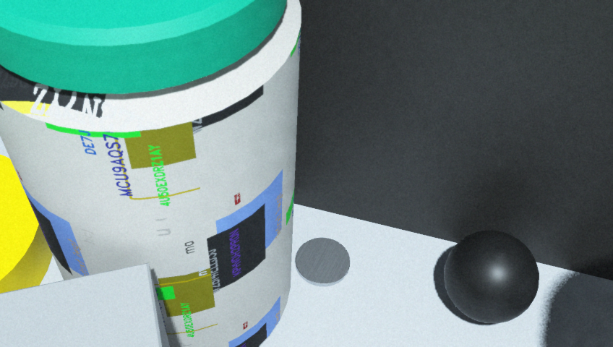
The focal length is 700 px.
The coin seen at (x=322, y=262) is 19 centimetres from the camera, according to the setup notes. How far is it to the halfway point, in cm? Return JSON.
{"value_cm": 9.5}
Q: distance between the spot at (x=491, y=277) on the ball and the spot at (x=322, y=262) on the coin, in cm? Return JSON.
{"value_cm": 4.6}
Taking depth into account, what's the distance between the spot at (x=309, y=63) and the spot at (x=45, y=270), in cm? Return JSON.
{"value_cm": 9}
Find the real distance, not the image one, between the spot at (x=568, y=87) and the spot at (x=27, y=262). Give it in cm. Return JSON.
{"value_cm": 13.4}
